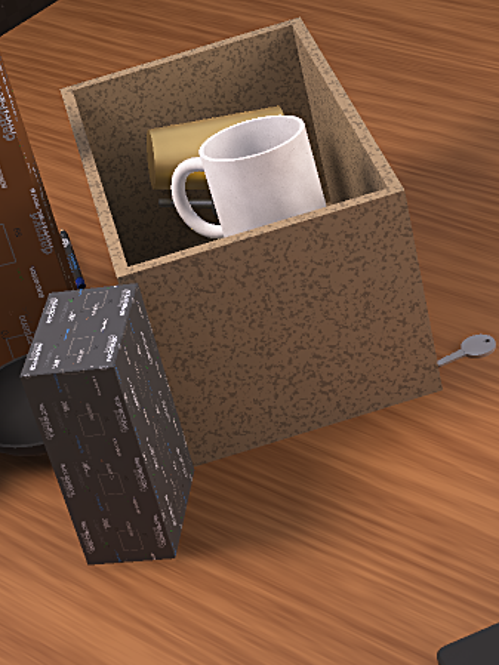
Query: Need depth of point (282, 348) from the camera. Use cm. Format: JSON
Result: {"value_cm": 126.9}
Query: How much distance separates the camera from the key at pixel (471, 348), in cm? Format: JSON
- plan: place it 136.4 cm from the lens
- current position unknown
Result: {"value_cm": 134.5}
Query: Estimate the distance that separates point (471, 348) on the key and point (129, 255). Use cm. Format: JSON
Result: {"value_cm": 33.8}
